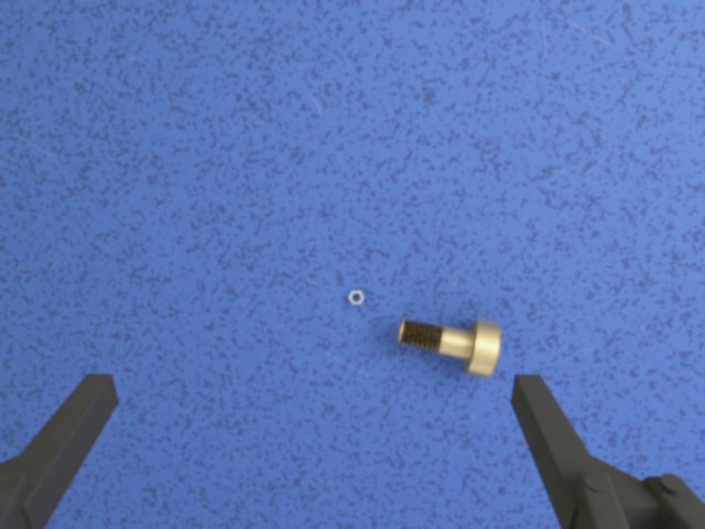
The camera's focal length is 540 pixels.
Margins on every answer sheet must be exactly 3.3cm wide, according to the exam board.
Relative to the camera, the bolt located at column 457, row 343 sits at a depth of 36cm.
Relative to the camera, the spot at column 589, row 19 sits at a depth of 36cm.
